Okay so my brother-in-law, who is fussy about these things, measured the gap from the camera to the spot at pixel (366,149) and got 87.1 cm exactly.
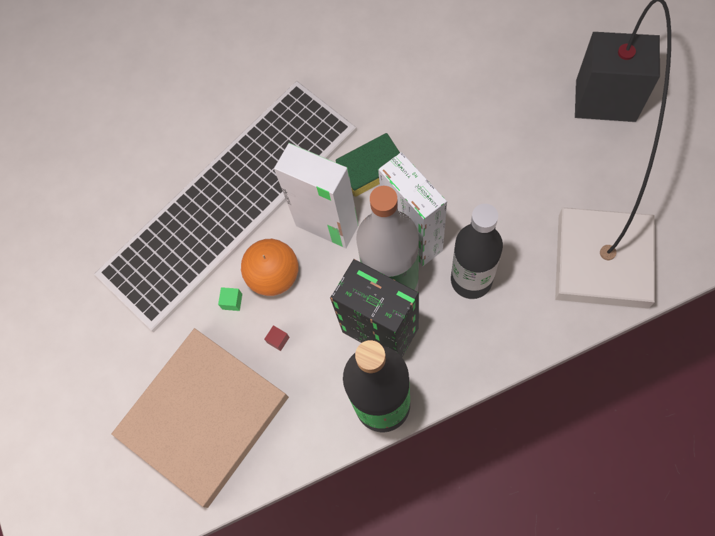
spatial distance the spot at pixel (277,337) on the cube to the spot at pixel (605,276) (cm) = 34.9
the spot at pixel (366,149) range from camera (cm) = 87.1
